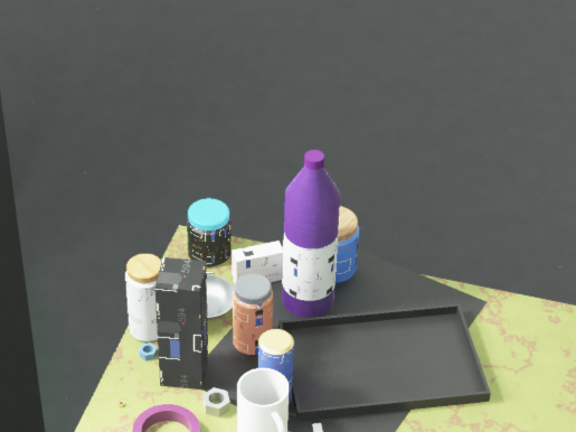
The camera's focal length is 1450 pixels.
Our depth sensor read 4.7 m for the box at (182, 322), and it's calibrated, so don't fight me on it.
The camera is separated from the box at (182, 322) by 4.7 m.
